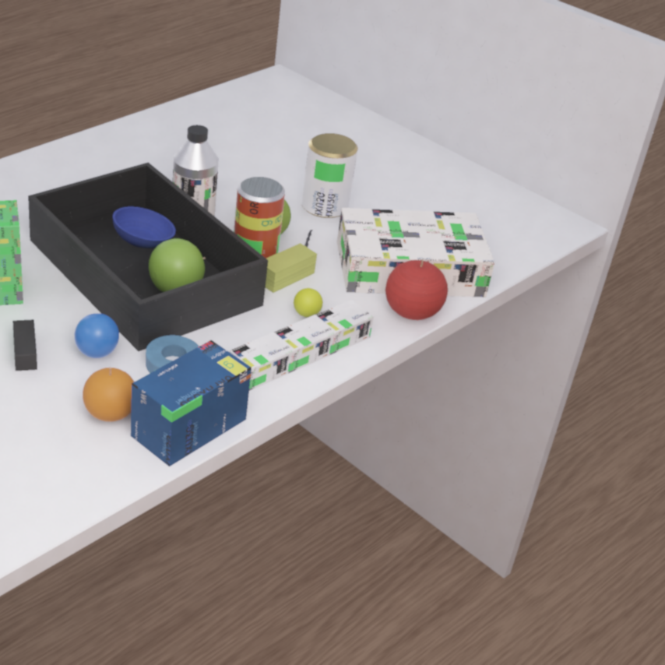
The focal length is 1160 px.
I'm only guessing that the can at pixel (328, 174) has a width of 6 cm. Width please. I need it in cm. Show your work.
Distance ≈ 173.1 cm
Edge pixels: (305, 172), (353, 178)
Span in the image = √((353 - 305)² + (178 - 172)²) = 48 px
Real span = distance · span in the image / focal length = 173.1 · 48 / 1160 = 7.2 cm
